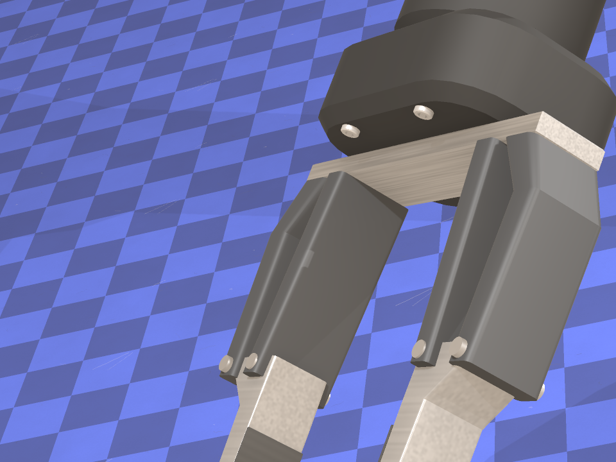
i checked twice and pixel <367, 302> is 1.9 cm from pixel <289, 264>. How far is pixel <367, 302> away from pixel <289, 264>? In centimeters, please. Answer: 1.9 centimeters.
